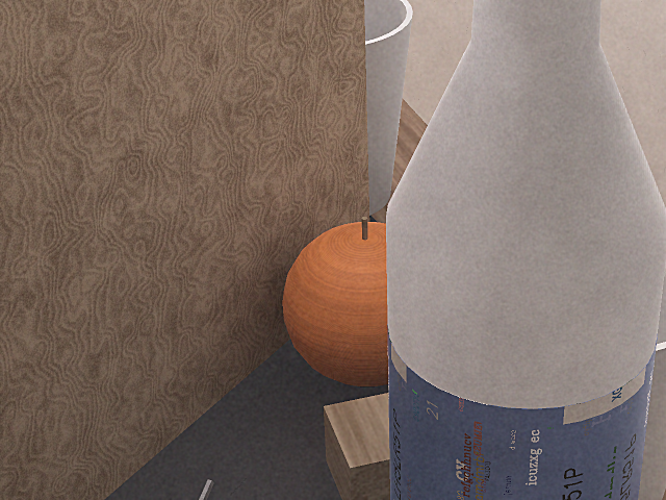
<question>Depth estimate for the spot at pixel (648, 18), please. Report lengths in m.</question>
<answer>Depth: 1.024 m.</answer>
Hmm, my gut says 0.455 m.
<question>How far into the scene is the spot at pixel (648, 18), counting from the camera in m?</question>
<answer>Depth: 1.024 m.</answer>
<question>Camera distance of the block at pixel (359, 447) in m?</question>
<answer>It's roughly 0.527 m from the lens.</answer>
